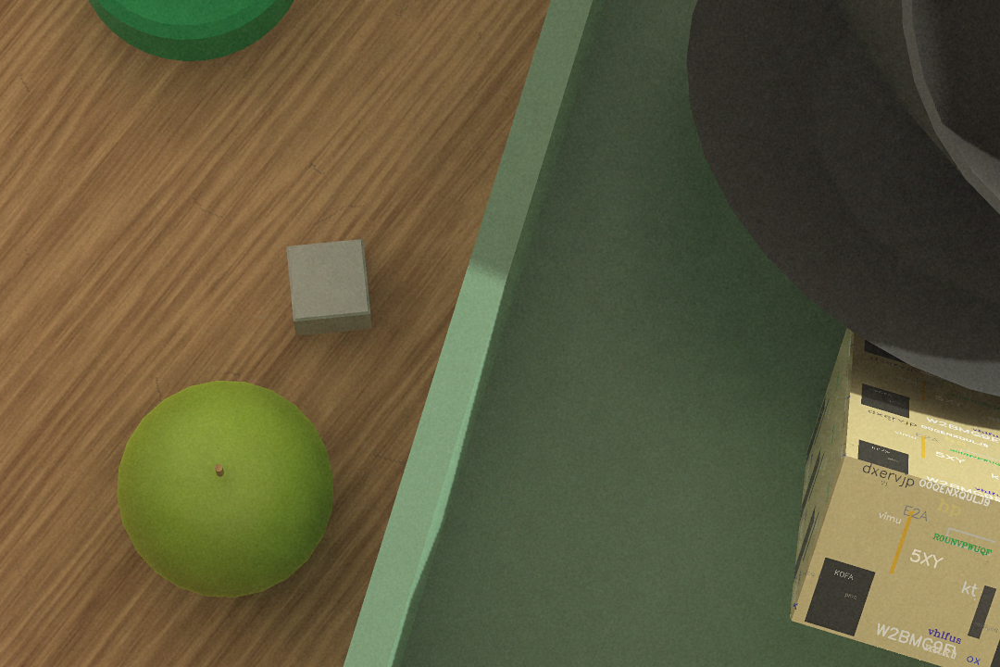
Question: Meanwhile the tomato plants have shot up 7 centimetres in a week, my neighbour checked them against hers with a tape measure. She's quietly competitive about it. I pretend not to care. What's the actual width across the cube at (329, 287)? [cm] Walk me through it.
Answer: Distance ≈ 117.5 cm
Edge pixels: (291, 291), (367, 283)
Apparent span = √((367 - 291)² + (291 - 283)²) = 76 px
Focal length ≈ 3400 px
True span = distance × apparent span / focal length = 117.5 × 76 / 3400 = 2.6 cm
